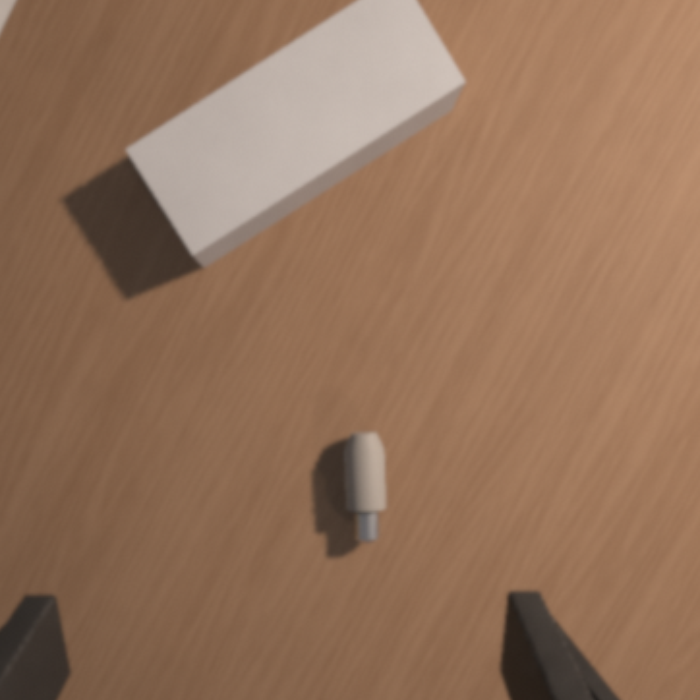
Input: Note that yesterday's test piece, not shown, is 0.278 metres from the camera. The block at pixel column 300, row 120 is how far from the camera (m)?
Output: About 0.261 metres
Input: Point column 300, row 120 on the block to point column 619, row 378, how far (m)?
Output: About 0.17 metres
